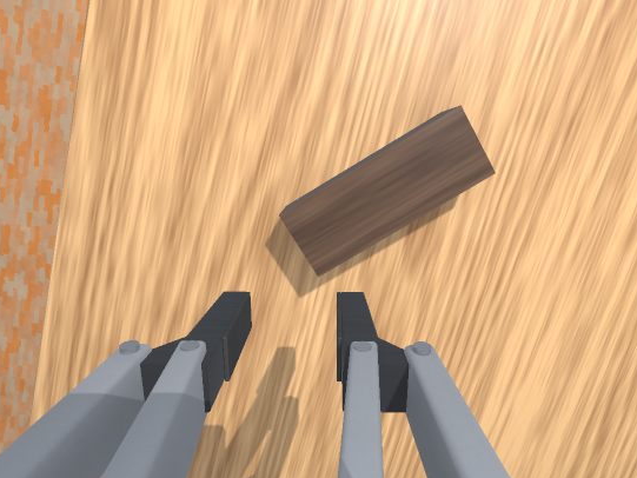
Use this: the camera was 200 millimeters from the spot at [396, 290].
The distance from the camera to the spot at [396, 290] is 200 millimeters.
